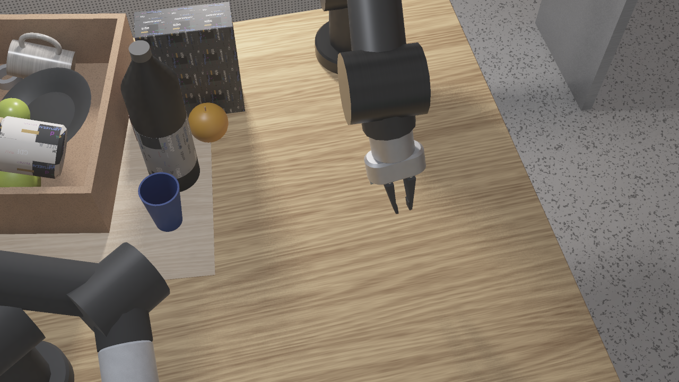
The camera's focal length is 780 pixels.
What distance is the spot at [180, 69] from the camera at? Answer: Around 1339 mm.
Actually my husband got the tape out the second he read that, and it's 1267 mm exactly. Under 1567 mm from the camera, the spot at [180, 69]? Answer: Yes.
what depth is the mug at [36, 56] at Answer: Around 1345 mm.
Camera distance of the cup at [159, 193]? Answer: Around 1227 mm.
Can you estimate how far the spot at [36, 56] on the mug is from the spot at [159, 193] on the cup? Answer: Around 358 mm.
